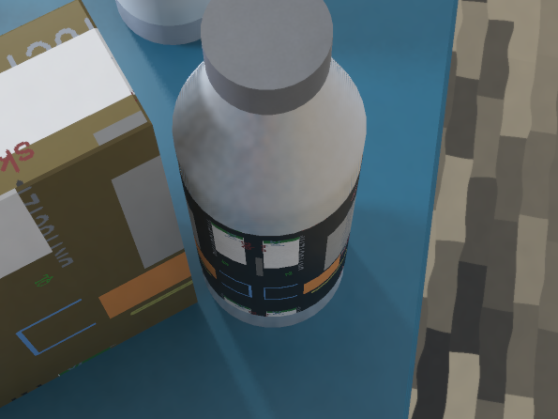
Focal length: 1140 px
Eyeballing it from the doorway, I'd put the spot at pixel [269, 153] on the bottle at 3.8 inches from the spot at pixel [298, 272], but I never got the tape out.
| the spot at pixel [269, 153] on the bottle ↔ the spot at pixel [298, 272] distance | 3 inches |
